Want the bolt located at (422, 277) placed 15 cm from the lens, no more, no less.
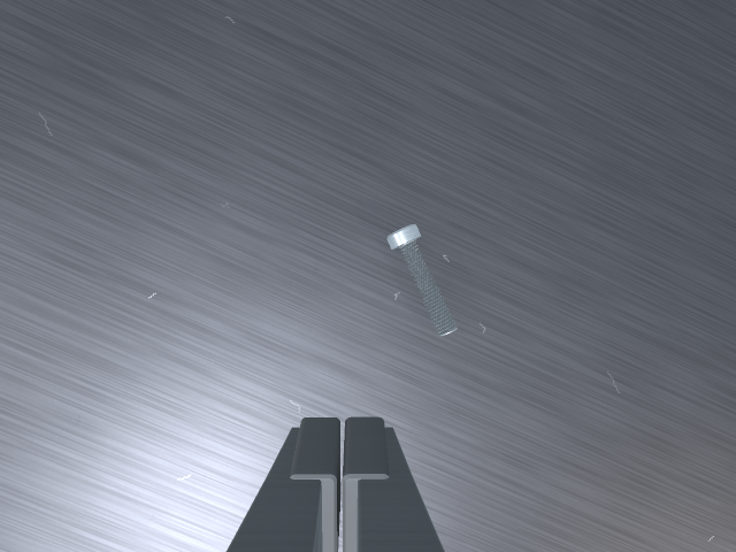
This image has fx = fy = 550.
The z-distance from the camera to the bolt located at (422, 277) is 21 cm.
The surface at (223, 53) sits 21 cm from the camera.
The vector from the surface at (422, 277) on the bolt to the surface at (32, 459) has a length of 15 cm.
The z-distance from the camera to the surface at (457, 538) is 21 cm.
